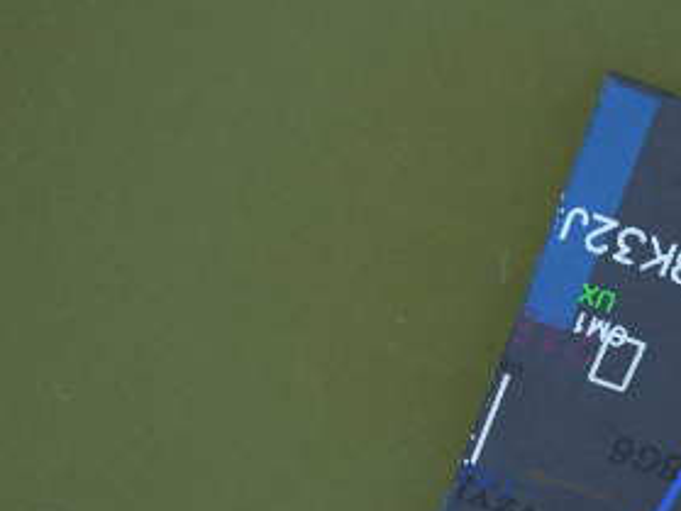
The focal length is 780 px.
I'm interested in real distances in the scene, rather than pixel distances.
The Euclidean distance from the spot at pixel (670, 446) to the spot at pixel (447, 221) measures 64 mm.
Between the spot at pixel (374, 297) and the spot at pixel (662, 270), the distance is 60 mm.
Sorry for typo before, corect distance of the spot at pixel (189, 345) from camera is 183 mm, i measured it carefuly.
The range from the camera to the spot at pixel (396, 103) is 151 mm.
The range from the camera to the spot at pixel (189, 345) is 183 mm.
